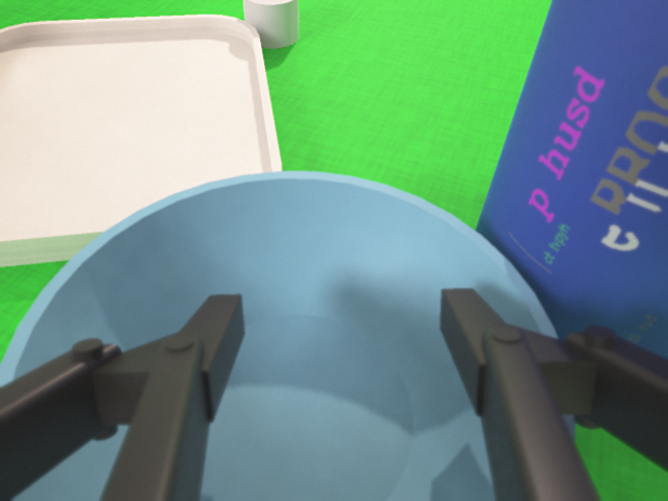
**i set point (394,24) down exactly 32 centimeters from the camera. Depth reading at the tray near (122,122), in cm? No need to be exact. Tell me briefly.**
Depth: 24 centimeters.

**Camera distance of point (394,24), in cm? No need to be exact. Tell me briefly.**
32 centimeters from the camera.

